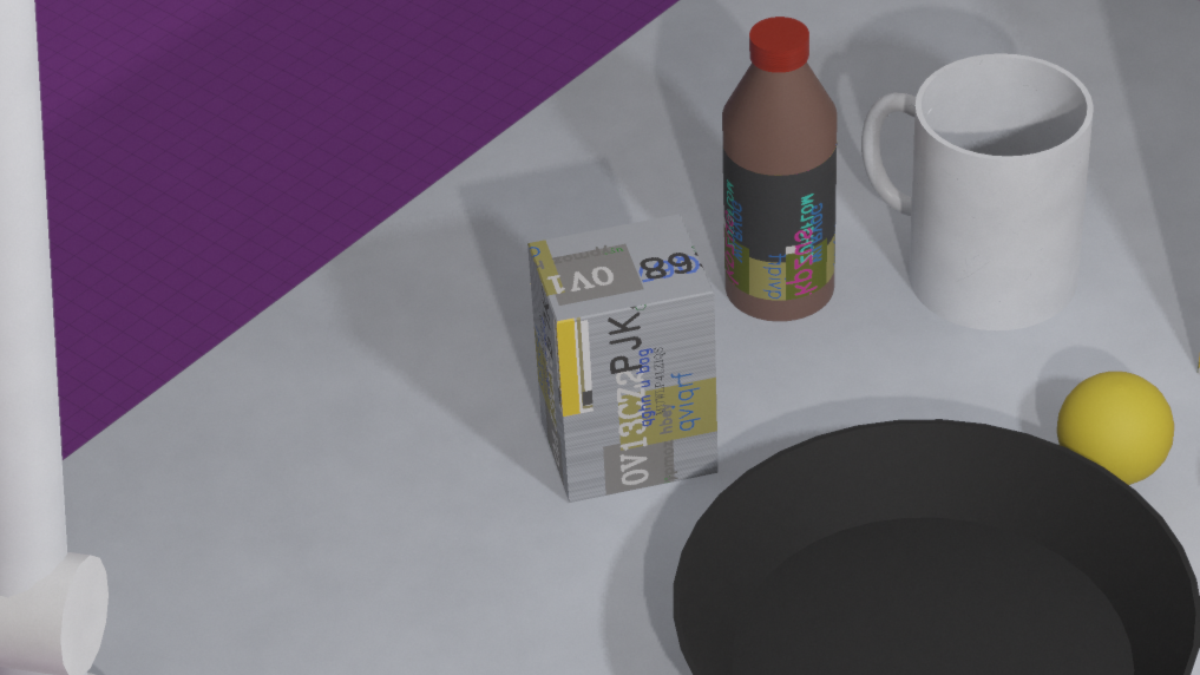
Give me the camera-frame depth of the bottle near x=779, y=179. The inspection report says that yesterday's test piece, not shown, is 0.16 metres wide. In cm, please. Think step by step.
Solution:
Physical span ≈ 5.7 cm
Opposite edges: (723, 169), (835, 169)
Apparent span = 835 - 723 = 112 px
Focal length ≈ 2910 px
Distance from the camera = focal length · physical span / apparent span = 2910 · 5.7 / 112 = 148.1 cm
